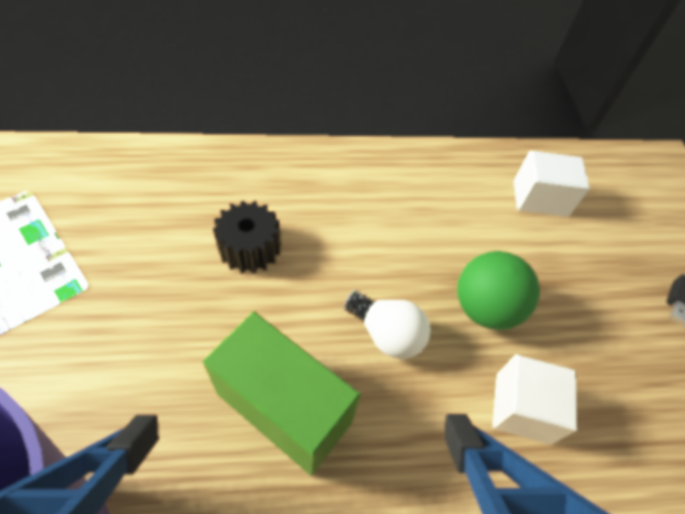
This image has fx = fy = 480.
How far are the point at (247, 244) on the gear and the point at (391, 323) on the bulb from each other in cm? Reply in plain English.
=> Measured in 3D, the distance from the point at (247, 244) on the gear to the point at (391, 323) on the bulb is 8.9 centimetres.
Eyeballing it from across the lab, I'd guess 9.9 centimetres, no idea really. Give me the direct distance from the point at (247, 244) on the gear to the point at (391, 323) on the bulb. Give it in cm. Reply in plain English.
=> As the crow flies, the point at (247, 244) on the gear to the point at (391, 323) on the bulb is 8.9 centimetres.
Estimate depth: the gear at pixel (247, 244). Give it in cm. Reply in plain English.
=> The distance between the lens and the gear at pixel (247, 244) is 26.2 centimetres.
